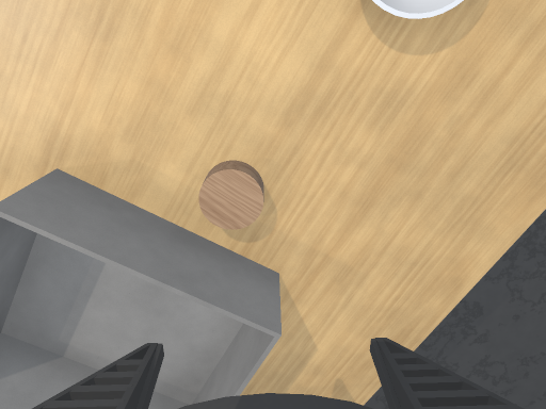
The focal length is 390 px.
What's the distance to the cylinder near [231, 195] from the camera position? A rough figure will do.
29 cm.
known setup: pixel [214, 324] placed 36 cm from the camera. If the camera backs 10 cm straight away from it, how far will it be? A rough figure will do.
46 cm.
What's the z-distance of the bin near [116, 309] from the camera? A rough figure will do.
35 cm.
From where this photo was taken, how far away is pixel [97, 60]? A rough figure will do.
28 cm.
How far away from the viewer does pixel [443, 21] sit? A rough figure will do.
27 cm.
